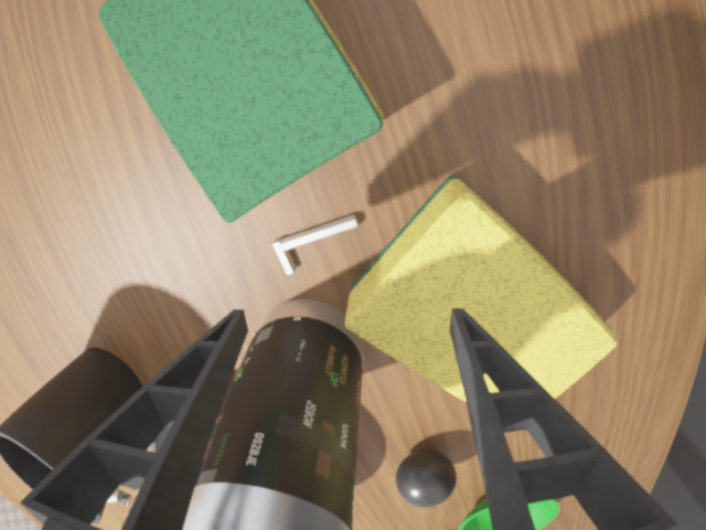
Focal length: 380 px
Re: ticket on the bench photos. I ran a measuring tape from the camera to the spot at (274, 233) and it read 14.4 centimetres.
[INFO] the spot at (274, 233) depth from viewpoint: 14.4 centimetres
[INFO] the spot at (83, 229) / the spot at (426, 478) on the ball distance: 20.4 centimetres
